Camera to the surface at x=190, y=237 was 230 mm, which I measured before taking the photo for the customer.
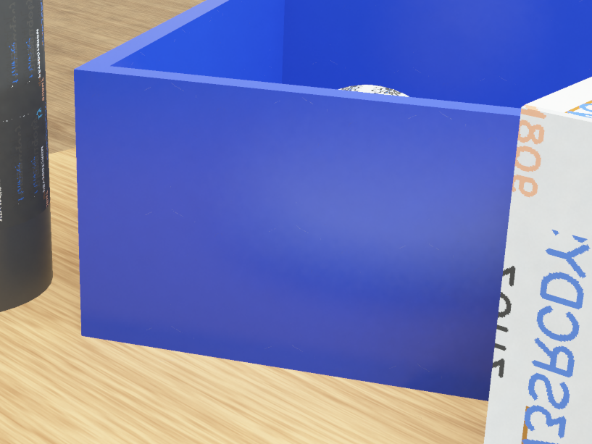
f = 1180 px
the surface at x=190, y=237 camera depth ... 230 mm
